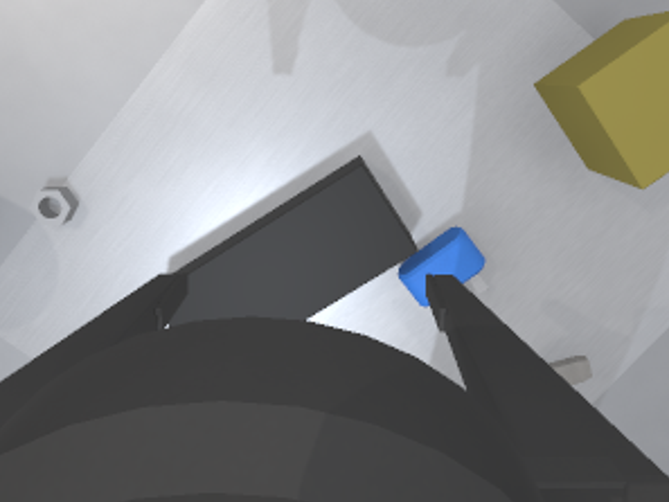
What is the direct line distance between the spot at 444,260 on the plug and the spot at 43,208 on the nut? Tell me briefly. Around 22.3 cm, point to point.
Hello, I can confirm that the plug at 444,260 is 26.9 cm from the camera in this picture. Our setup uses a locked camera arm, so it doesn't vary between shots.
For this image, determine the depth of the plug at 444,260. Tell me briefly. The depth is 26.9 cm.
